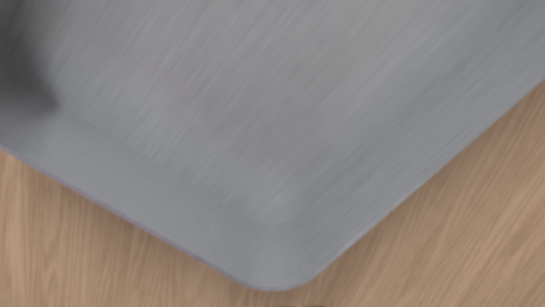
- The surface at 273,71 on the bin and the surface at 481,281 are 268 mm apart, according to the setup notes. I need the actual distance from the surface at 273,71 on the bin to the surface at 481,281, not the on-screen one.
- Using the given value, 268 mm.
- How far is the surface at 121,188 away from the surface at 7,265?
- Straight line: 183 mm.
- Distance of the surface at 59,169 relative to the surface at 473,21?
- I get 275 mm.
